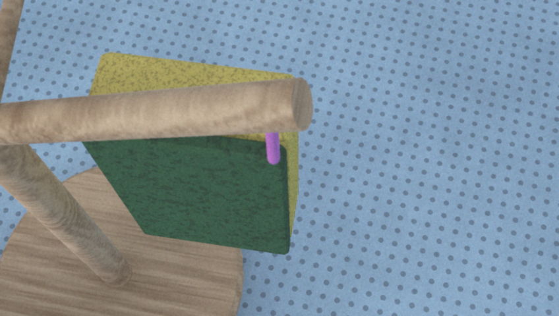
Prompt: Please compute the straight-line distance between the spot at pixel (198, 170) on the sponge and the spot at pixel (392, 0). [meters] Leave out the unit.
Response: 0.305

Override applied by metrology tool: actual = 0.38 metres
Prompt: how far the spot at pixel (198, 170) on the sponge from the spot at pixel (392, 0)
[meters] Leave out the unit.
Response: 0.38

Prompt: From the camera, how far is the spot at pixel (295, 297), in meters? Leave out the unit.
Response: 0.476

